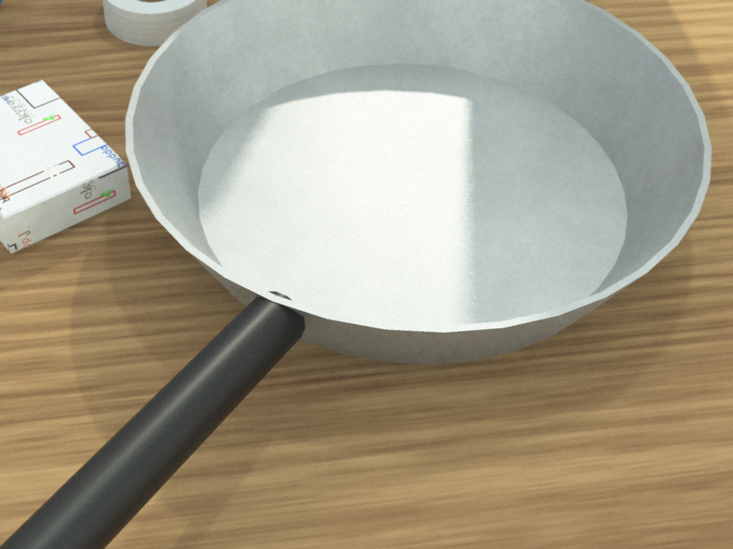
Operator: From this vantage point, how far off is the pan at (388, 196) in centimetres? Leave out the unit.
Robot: 56.9
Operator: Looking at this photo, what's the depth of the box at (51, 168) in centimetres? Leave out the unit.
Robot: 54.9
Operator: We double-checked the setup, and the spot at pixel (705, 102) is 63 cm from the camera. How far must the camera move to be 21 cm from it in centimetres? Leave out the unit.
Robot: 42
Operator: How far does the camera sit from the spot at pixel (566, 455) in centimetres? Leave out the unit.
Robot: 47.9
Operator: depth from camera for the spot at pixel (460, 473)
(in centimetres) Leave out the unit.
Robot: 47.2
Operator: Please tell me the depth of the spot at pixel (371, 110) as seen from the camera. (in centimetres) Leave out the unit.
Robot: 61.1
